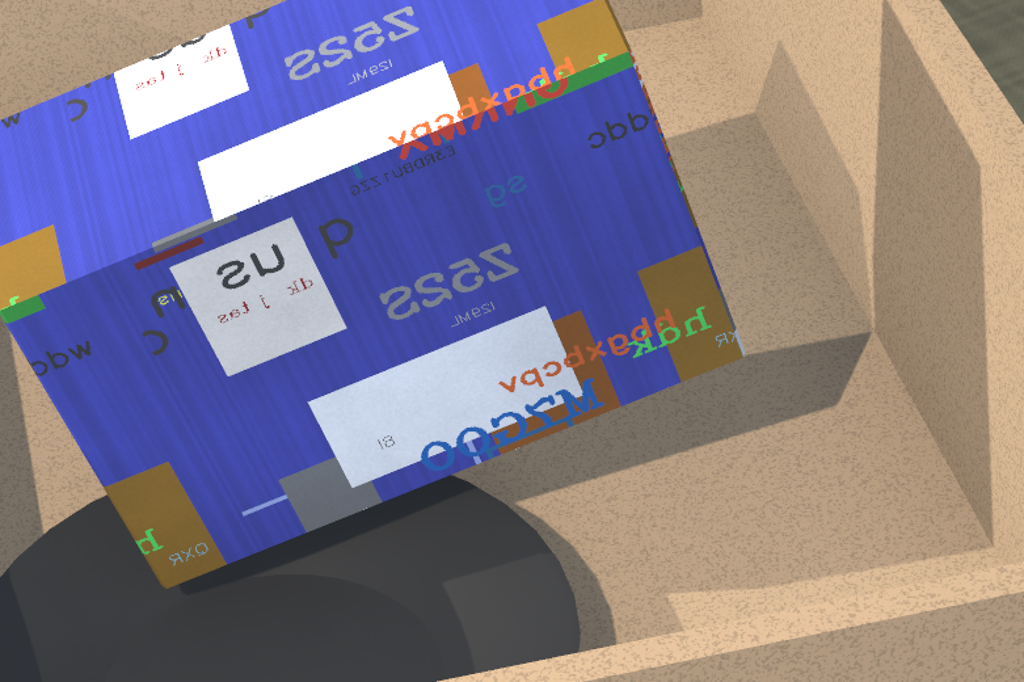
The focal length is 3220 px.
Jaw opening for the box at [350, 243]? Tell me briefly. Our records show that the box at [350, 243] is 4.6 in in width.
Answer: In reality, the box at [350, 243] is 4.6 in wide.
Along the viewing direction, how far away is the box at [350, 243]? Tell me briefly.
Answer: The distance between the lens and the box at [350, 243] is 22 in.
